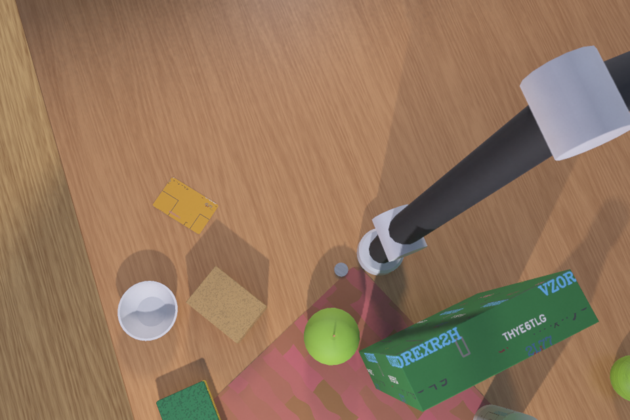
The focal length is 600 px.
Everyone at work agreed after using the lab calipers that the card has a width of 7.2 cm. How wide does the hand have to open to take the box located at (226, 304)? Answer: 8.8 cm
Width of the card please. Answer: 7.2 cm
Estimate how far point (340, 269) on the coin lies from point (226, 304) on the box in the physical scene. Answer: 24.4 cm
